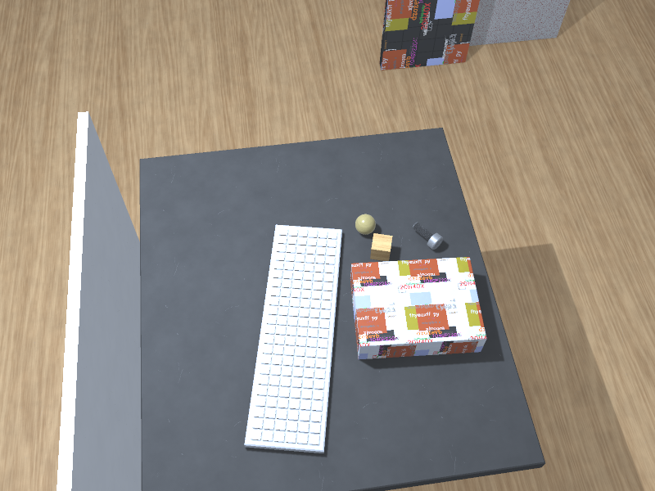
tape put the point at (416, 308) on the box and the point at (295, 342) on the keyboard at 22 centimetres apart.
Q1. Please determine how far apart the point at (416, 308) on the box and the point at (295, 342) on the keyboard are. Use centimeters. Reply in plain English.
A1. You said it's 22 centimetres.

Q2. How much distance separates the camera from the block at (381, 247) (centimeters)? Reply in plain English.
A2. That's 133.4 centimetres.

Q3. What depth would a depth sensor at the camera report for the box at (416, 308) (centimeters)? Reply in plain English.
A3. 124.4 centimetres.

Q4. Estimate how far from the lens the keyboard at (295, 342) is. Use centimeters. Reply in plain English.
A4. It's 125.2 centimetres away.

